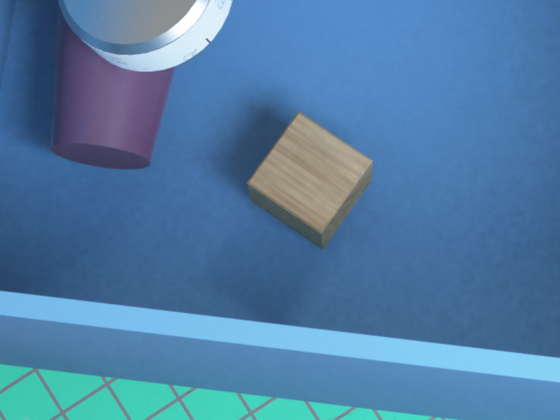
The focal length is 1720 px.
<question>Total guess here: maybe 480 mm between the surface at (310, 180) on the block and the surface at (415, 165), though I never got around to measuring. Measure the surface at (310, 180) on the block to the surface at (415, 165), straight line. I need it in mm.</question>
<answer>76 mm</answer>
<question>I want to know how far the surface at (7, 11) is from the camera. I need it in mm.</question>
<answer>959 mm</answer>
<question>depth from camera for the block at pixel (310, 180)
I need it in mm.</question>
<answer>898 mm</answer>
